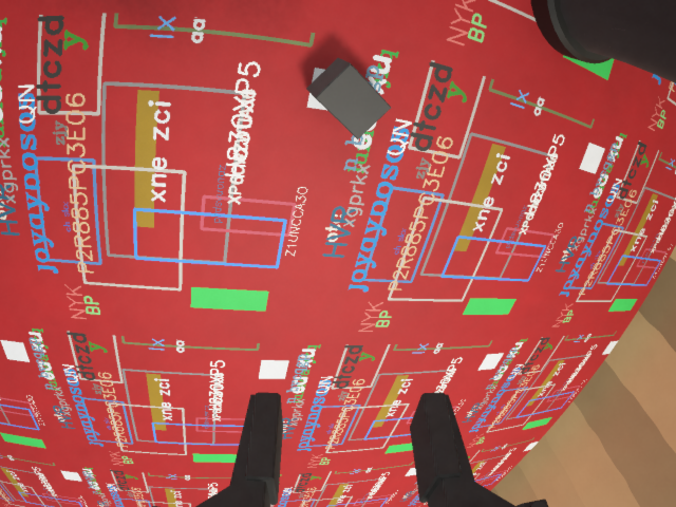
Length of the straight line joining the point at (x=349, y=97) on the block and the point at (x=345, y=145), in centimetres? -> 4.4 cm
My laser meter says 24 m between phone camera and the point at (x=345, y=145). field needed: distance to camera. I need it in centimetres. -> It looks closer to 24 cm, so I'd double-check that 24 m.
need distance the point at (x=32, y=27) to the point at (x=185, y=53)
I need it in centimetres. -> 9.1 cm
